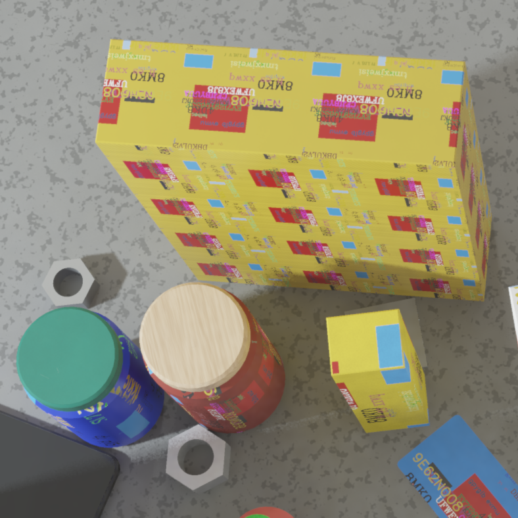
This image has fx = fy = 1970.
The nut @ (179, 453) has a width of 1.9 in.
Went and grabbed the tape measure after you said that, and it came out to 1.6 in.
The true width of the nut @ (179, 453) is 1.6 in.
